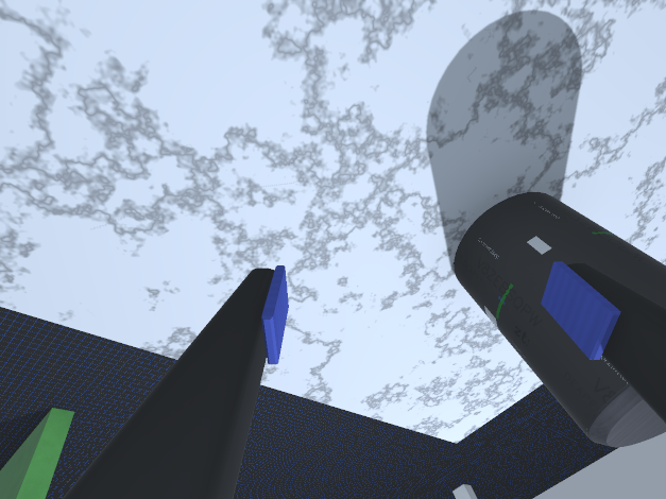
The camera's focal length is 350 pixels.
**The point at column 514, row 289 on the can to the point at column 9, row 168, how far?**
About 214 millimetres

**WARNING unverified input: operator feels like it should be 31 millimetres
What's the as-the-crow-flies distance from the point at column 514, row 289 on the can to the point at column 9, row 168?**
About 214 millimetres

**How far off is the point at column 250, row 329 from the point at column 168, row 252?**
About 120 millimetres

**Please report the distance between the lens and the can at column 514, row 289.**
About 168 millimetres

